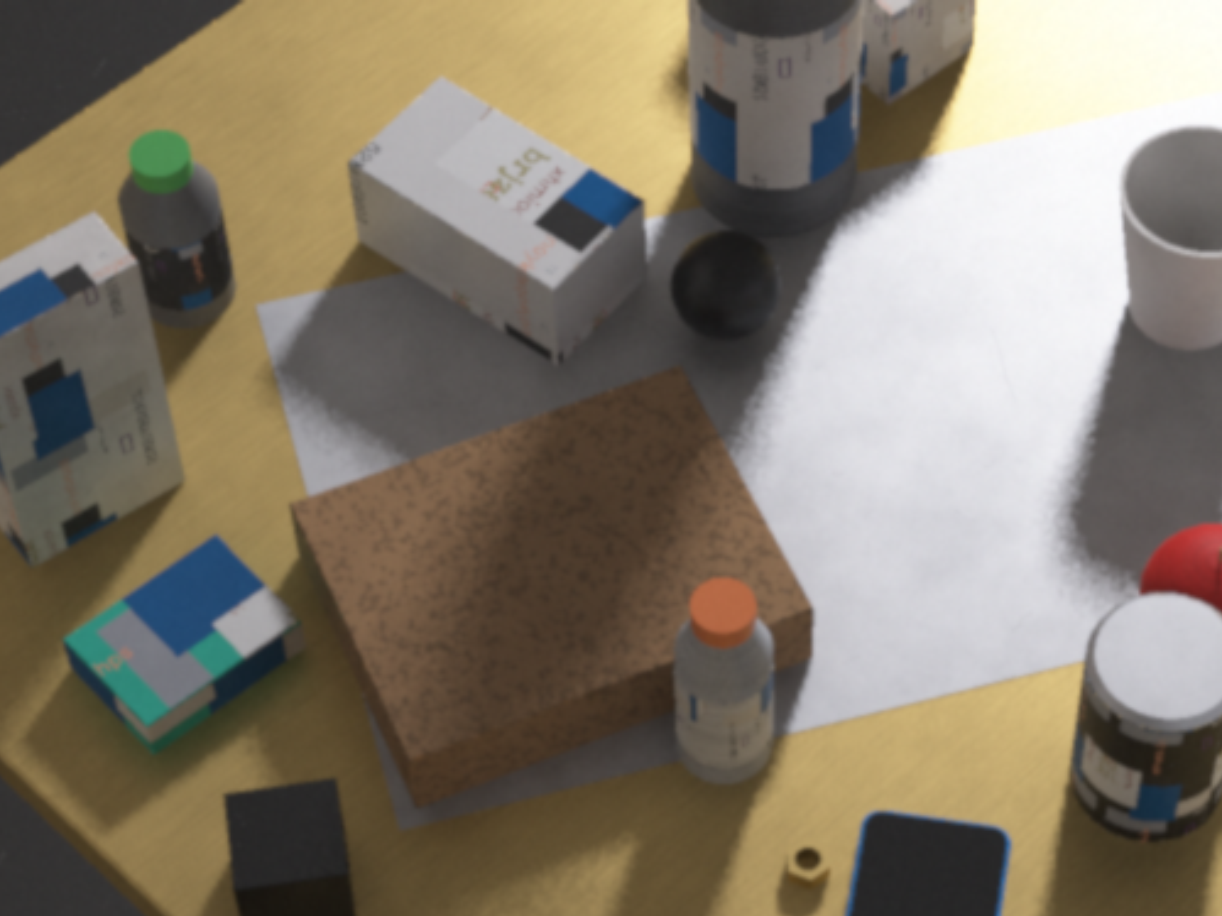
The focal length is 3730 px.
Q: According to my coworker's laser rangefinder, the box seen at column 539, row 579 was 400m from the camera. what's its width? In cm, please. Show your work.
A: 400m can't be right, so I'll go by the picture.
Depth ≈ 178.0 cm
Edge pixels: (346, 658), (756, 502)
Apparent size = √((756 − 346)² + (658 − 502)²) = 439 px
Actual size = depth × apparent size ÷ focal length = 178.0 × 439 ÷ 3730 = 20.9 cm
